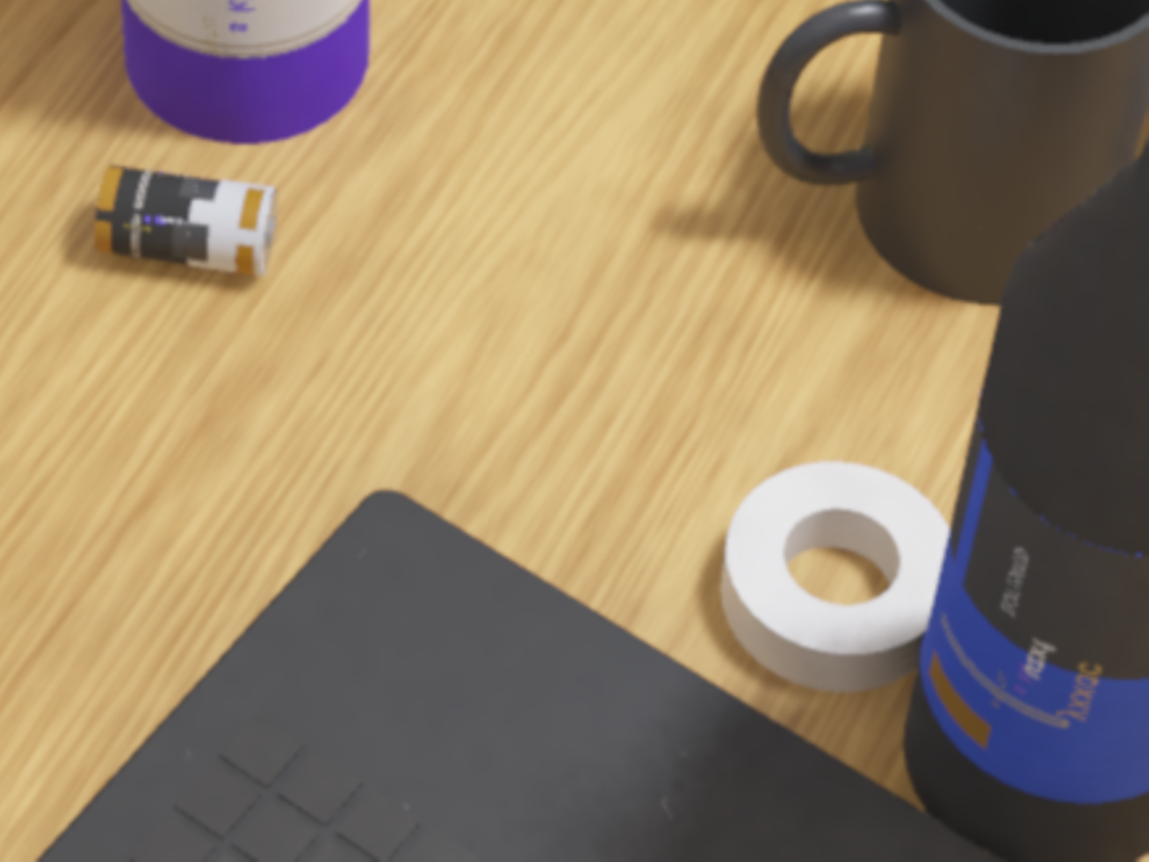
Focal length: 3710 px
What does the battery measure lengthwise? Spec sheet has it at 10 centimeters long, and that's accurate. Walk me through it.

True size = 10.0 cm (as stated)
Answer: 10.0 cm
